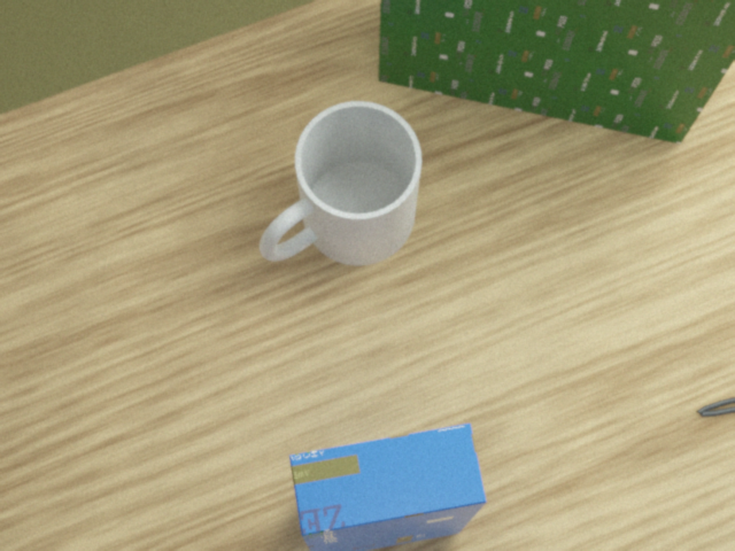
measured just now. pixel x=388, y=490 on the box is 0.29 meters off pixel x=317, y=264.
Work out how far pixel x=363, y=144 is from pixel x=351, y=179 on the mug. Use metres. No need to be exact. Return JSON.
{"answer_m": 0.04}

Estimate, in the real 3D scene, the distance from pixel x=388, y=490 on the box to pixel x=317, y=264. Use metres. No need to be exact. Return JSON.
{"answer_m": 0.29}

